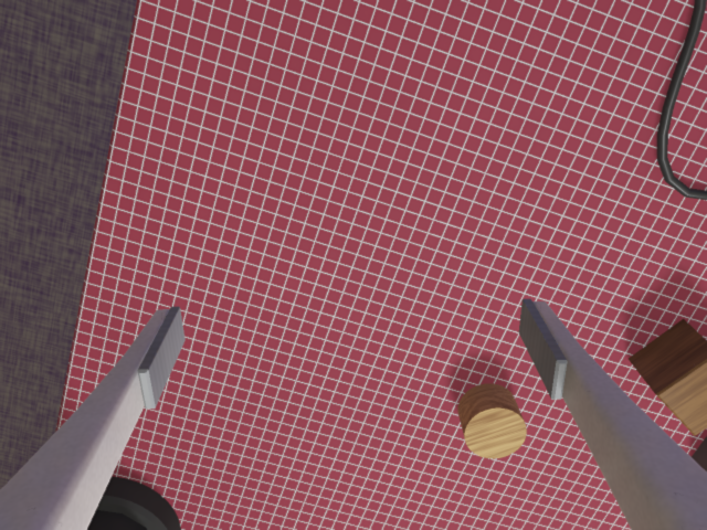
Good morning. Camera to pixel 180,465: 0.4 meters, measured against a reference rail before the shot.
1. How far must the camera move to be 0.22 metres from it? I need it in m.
0.18 metres
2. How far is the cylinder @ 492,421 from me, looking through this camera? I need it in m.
0.357 metres
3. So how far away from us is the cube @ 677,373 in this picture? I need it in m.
0.333 metres
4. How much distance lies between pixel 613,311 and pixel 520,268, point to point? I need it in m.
0.063 metres
